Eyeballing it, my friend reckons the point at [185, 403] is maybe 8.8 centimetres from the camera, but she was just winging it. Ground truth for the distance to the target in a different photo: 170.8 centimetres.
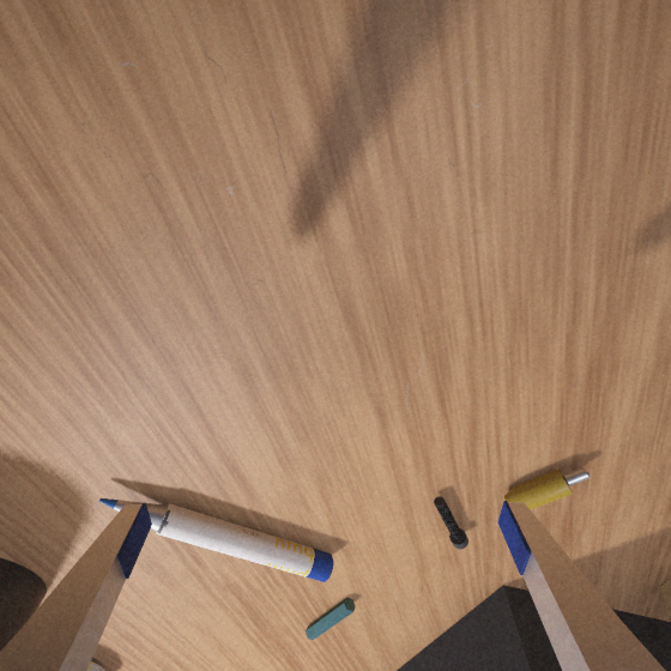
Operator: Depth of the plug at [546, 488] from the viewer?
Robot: 19.8 centimetres
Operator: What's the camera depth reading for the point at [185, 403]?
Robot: 18.1 centimetres
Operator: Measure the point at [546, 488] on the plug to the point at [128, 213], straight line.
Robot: 21.5 centimetres
